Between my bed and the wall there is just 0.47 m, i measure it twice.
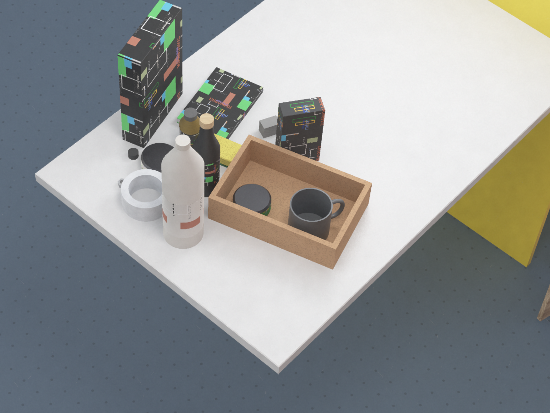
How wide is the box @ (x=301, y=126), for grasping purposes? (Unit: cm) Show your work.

Depth ≈ 295.9 cm
Endpoints: (276, 124), (322, 129)
Span in the image = √((322 - 276)² + (129 - 124)²) = 46 px
Focal length ≈ 1340 px
True span = depth × span in the image / focal length = 295.9 × 46 / 1340 = 10.2 cm
